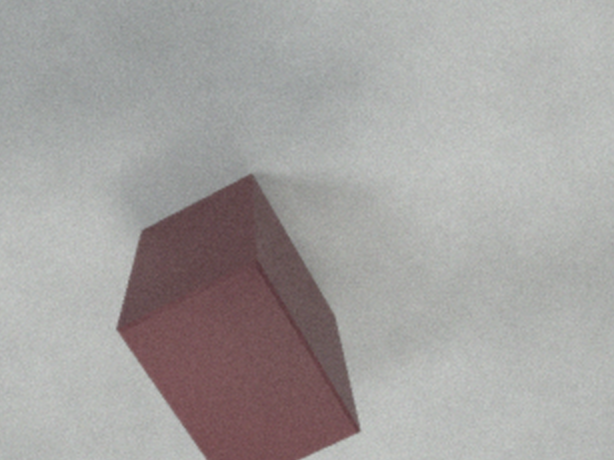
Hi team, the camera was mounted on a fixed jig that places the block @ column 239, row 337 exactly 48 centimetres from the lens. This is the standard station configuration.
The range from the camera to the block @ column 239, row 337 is 48 centimetres.
